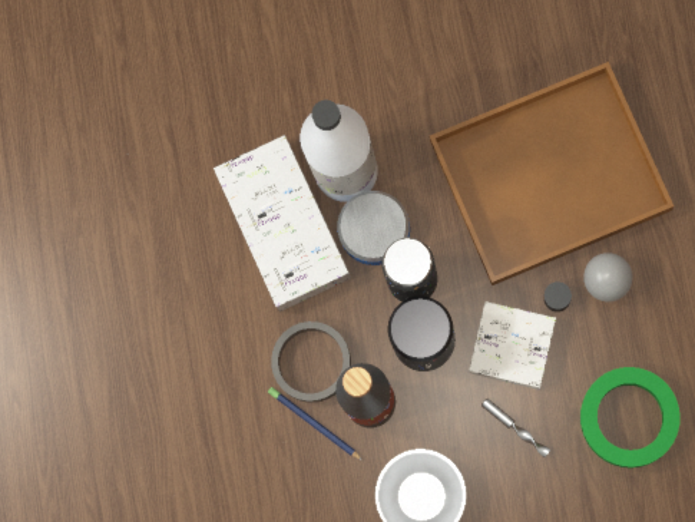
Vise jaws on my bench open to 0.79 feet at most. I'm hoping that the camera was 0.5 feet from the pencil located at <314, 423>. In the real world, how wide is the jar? approximately 0.2 feet
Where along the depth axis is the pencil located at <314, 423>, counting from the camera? approximately 8 feet
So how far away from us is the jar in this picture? approximately 7.7 feet
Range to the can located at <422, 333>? approximately 7.8 feet
